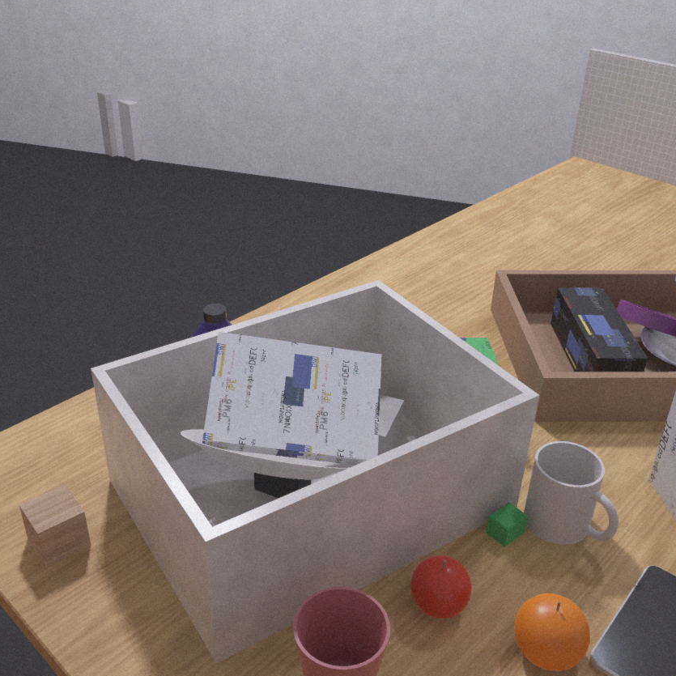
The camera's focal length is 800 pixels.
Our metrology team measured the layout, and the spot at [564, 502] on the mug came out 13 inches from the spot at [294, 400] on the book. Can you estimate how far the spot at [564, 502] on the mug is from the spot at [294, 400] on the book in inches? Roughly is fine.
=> 13 inches.
